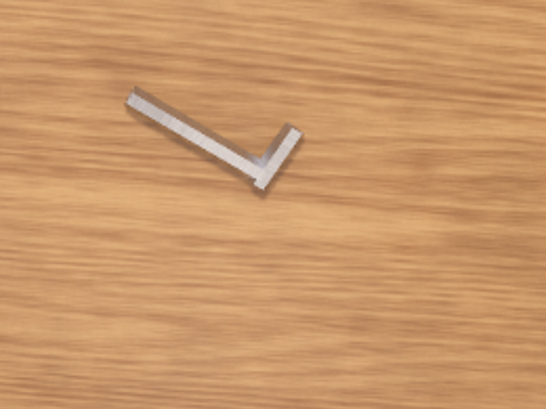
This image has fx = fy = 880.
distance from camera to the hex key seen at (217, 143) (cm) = 34.9
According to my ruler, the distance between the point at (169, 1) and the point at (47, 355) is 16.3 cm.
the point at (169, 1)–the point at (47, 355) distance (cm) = 16.3
